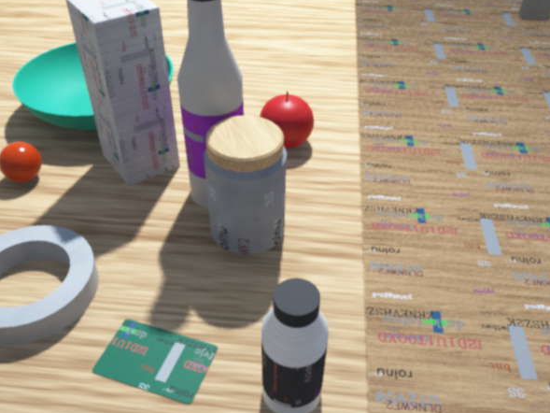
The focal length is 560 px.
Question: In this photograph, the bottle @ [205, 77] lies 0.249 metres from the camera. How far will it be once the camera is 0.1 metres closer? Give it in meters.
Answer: 0.149 metres

